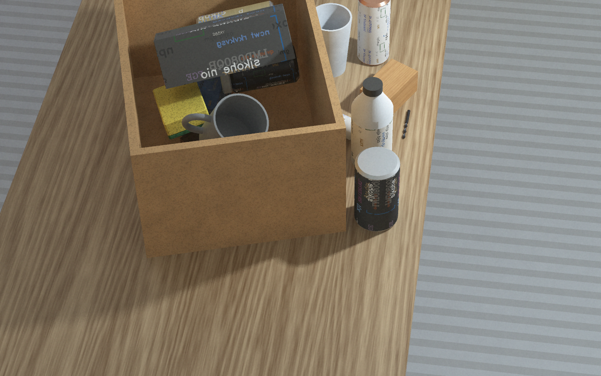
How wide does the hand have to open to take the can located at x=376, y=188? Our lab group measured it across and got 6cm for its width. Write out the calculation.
Physical span = 6.0 cm (from the question)
No estimate is needed, so the answer is 6.0 cm.
